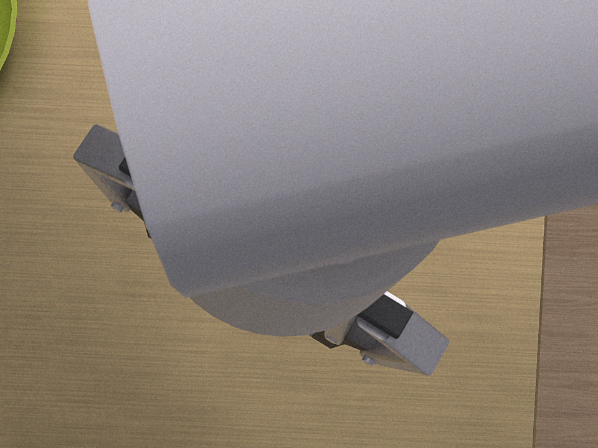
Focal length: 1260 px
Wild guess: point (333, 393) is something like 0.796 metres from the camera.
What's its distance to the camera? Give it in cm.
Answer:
74 cm
